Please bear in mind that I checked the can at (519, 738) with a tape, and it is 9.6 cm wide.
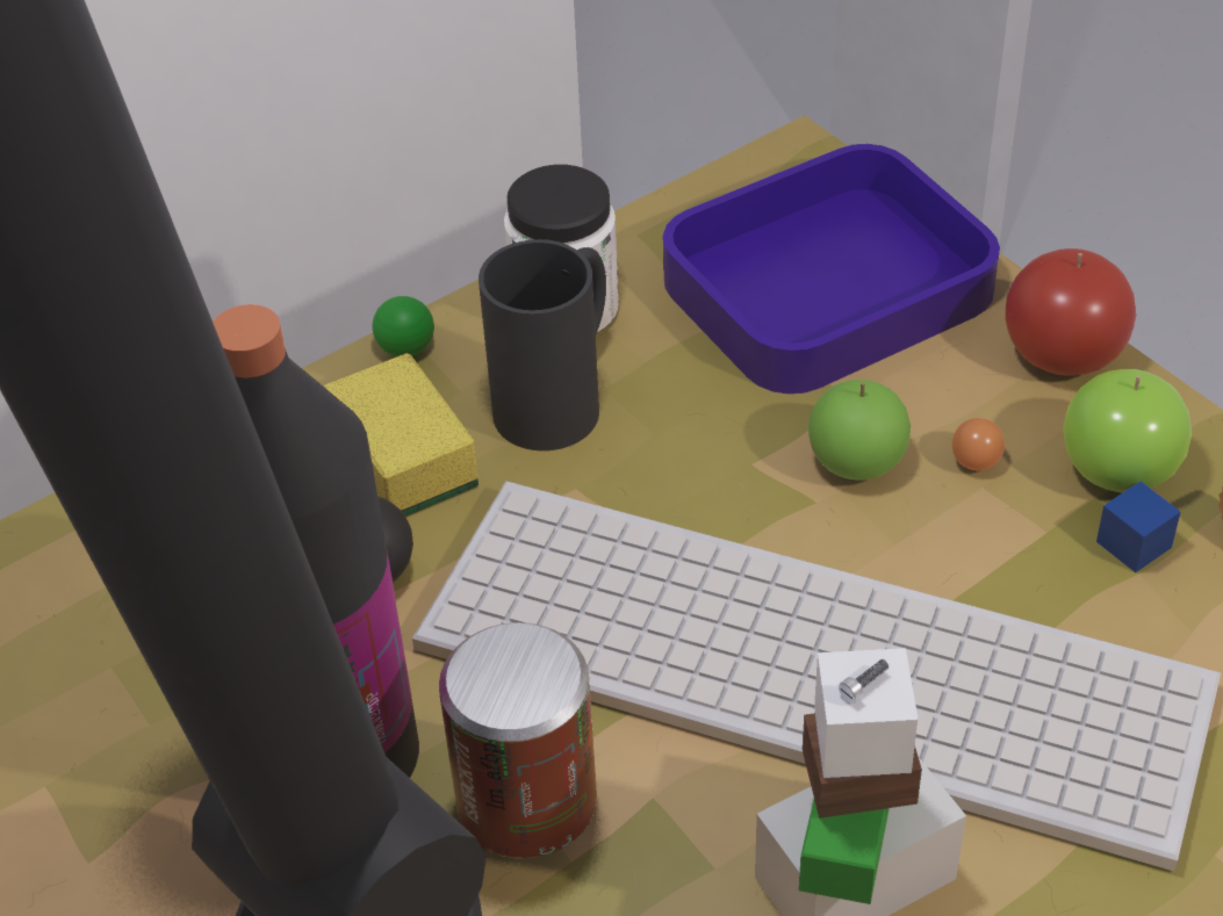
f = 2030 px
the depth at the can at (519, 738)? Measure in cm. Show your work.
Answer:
Physical span = 9.6 cm (given)
Opposite edges: (447, 748), (592, 732)
Span in pixels = sqrt((592 - 447)**2 + (748 - 732)**2) = 146 px
Depth = focal length * physical span / span in pixels = 2030 * 9.6 / 146 = 133.5 cm
